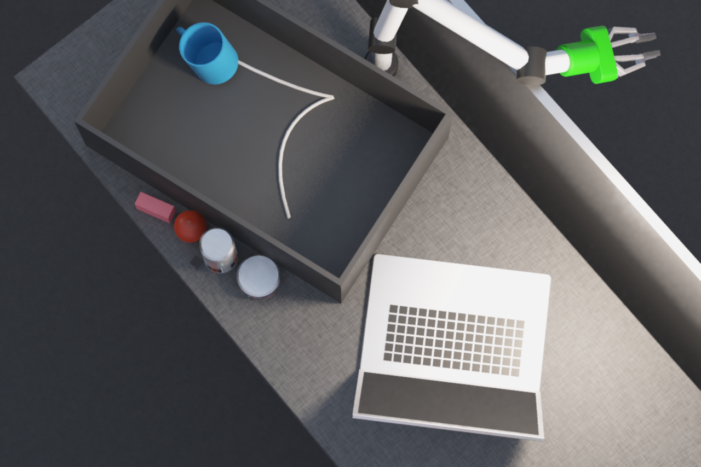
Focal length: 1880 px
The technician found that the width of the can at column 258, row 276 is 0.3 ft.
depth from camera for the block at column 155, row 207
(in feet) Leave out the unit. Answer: 13
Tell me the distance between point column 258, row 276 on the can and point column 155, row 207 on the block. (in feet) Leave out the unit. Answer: 0.9
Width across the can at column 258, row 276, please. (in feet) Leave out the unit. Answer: 0.3
